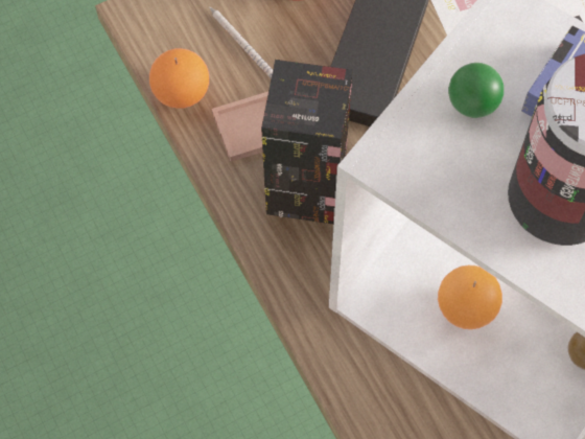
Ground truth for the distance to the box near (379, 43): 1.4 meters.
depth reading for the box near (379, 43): 1.4 meters
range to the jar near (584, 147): 0.82 meters
